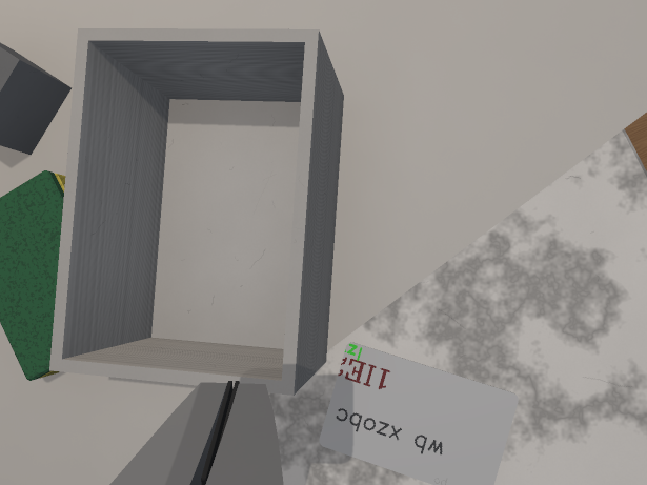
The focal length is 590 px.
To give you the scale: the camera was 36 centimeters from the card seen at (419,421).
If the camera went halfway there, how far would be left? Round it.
18 centimeters.

